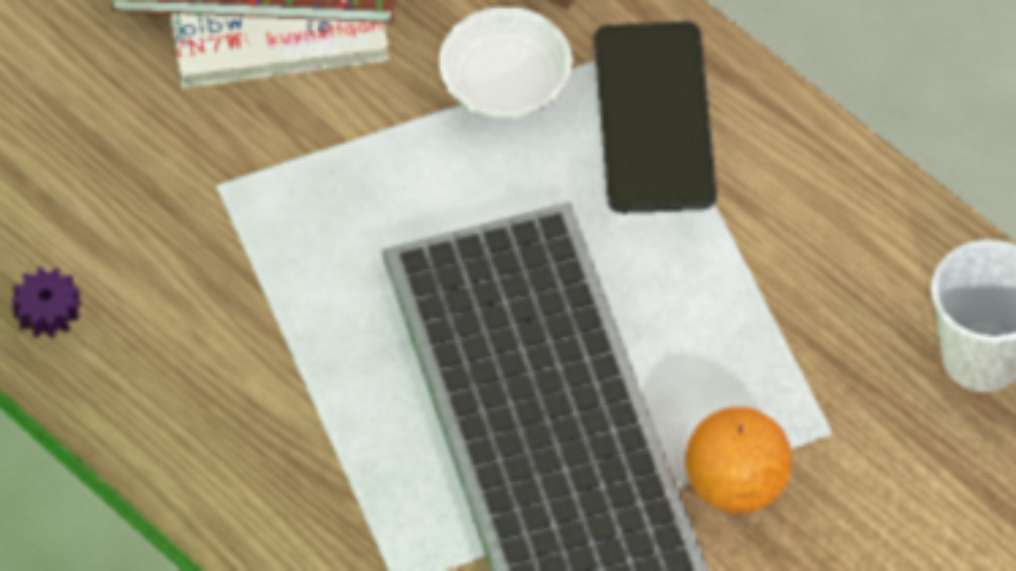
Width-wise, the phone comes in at 0.07 m.
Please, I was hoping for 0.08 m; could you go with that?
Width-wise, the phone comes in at 0.07 m.
